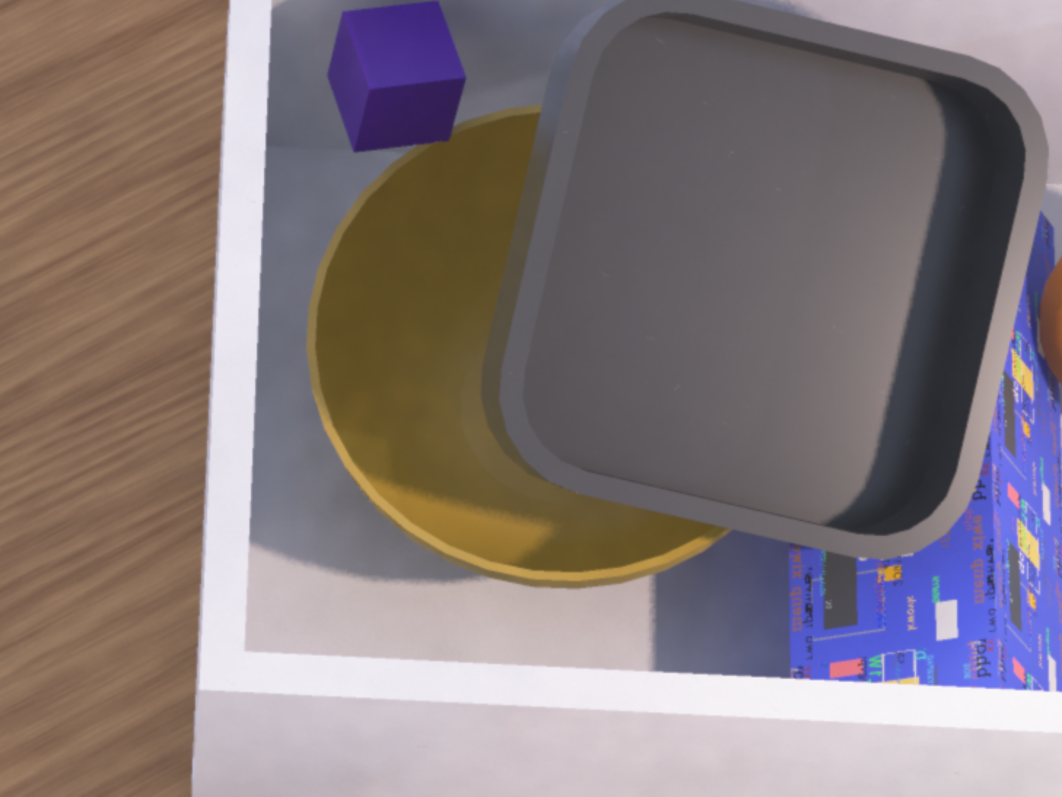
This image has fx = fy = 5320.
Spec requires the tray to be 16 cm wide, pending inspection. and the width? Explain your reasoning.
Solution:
Depth ≈ 174.3 cm
Opposite edges: (518, 214), (1011, 328)
Size in pixels = √((1011 − 518)² + (328 − 214)²) = 506 px
Physical size = depth × size in pixels / focal length = 174.3 × 506 / 5320 = 16.6 cm
